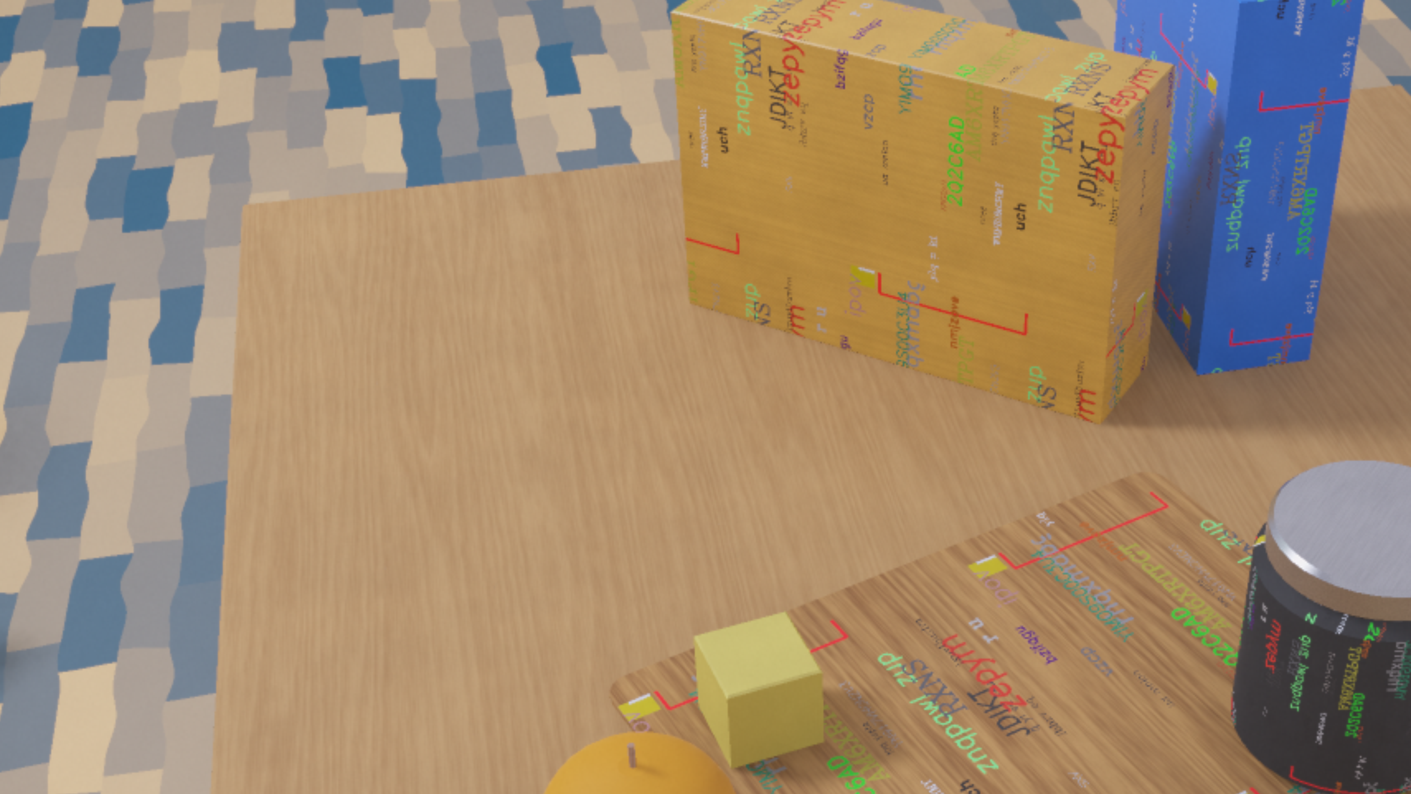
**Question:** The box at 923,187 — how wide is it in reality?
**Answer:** 24.4 cm.

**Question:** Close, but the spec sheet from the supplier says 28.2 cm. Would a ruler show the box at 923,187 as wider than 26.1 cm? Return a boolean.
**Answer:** True

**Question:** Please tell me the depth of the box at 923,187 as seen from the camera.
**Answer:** 113.4 cm.

